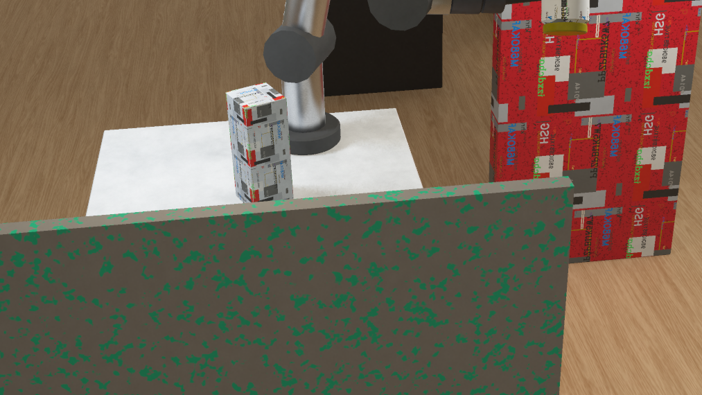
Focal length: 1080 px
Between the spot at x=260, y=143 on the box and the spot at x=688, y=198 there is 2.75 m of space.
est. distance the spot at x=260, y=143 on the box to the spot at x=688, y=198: 2.75 m
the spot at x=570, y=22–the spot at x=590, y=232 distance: 1.9 m
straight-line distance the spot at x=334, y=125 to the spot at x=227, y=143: 0.28 m
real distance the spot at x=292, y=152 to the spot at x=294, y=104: 0.12 m
